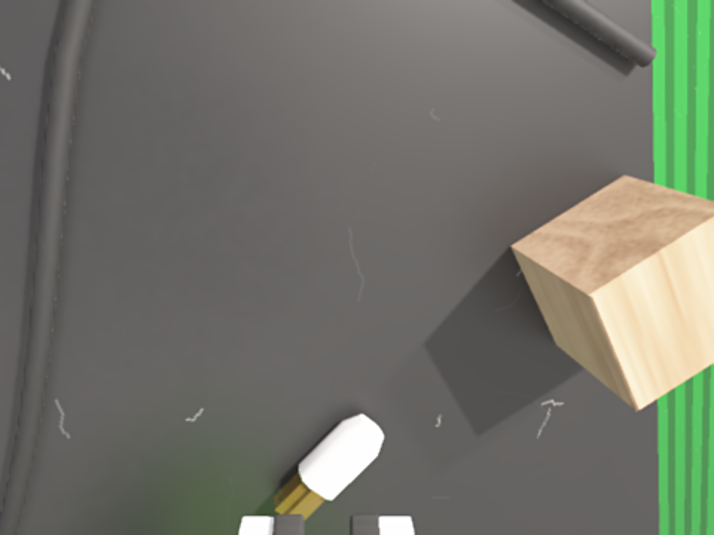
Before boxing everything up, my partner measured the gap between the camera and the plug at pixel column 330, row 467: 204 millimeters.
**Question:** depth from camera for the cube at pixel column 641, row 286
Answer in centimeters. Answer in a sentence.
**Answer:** Seen from the camera, the cube at pixel column 641, row 286 lies at a depth of 16.7 centimetres.

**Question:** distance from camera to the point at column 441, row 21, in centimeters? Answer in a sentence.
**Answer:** Seen from the camera, the point at column 441, row 21 lies at a depth of 17.5 centimetres.

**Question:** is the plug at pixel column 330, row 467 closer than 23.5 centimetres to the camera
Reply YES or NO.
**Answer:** YES

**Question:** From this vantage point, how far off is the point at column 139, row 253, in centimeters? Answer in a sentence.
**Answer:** In camera coordinates, the point at column 139, row 253 has a depth of 17.6 centimetres.

